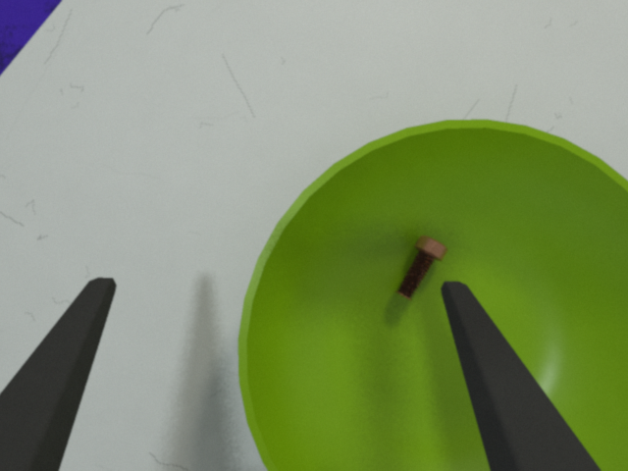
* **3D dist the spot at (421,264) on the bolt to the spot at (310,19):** 5 inches
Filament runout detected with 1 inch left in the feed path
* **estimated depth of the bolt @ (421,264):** 7 inches
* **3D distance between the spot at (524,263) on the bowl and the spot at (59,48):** 9 inches
